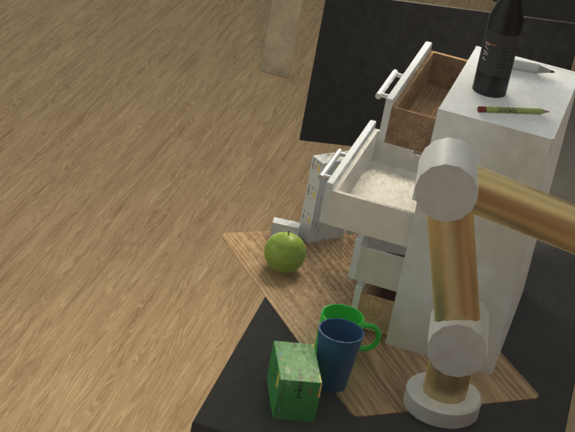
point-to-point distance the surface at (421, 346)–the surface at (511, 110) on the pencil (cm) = 46
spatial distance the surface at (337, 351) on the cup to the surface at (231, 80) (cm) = 338
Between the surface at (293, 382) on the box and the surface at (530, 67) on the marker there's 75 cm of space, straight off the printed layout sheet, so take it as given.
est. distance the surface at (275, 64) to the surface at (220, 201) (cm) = 111
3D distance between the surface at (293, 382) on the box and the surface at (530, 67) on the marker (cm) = 75
